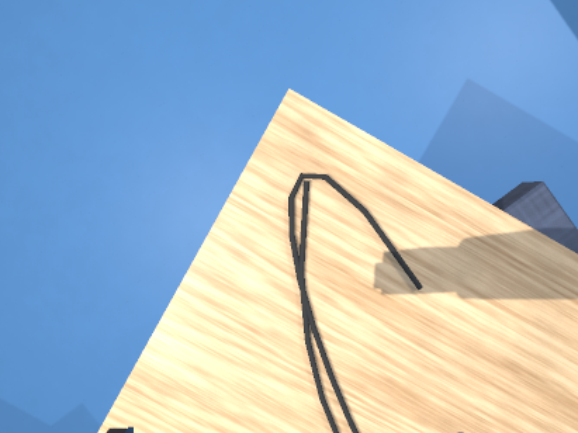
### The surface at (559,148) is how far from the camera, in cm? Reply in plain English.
Approximately 103.8 centimeters.

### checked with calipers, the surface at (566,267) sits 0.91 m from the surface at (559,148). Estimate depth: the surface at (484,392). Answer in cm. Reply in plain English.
It's 28.6 centimeters away.

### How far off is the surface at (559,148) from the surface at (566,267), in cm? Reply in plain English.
The answer is 91 centimeters.

